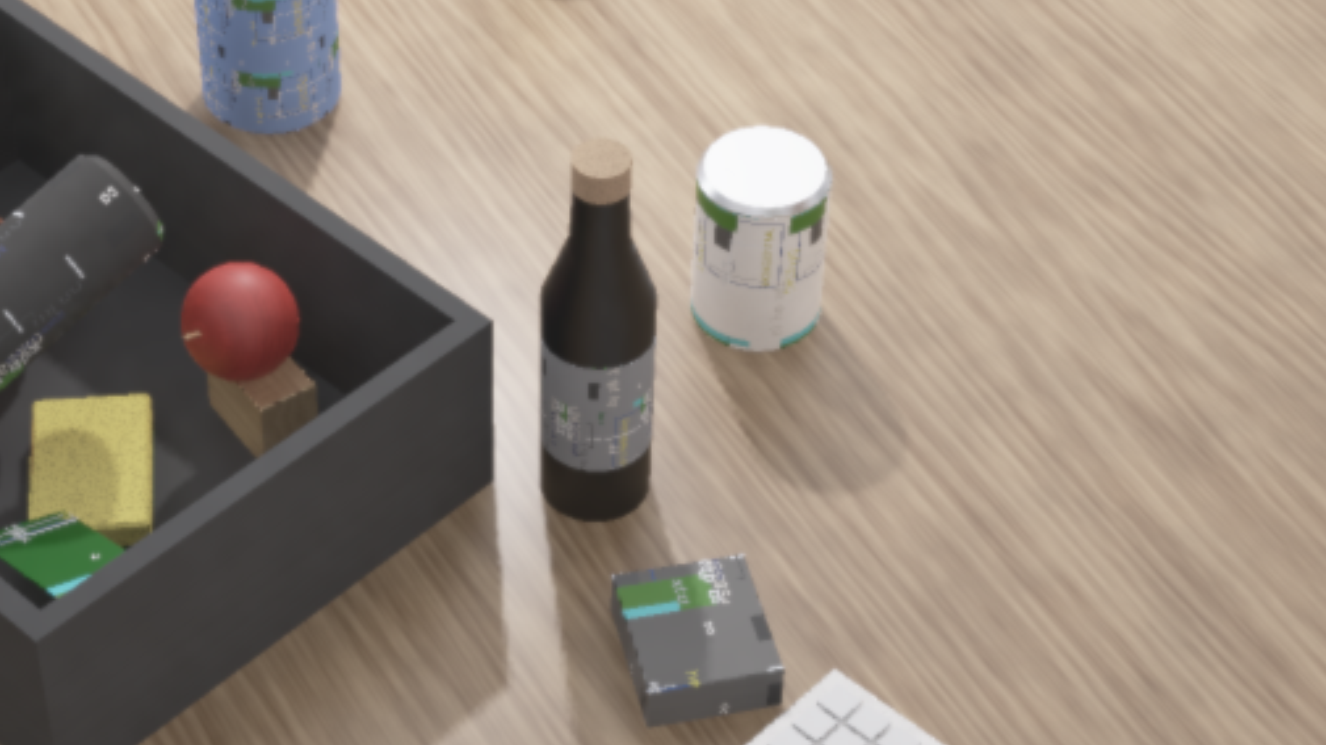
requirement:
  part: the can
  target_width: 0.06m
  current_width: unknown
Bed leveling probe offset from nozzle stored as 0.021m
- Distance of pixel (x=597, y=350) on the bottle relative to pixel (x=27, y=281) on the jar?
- 0.29m
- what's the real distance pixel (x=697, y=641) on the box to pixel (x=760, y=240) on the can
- 0.24m
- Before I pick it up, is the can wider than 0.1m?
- No
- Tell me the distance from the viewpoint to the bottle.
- 1.57m
